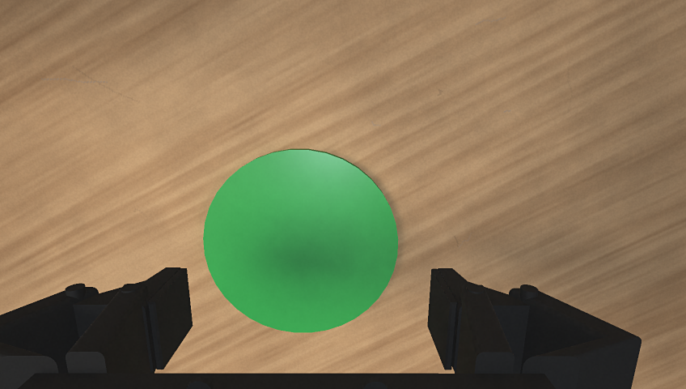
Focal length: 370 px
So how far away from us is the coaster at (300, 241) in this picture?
around 16.4 cm
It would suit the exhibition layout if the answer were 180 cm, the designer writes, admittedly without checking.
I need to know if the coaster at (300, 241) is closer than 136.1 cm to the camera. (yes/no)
yes
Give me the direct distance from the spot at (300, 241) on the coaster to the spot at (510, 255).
around 9.8 cm
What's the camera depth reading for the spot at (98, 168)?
around 16 cm
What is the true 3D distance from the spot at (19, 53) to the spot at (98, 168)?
around 5.3 cm
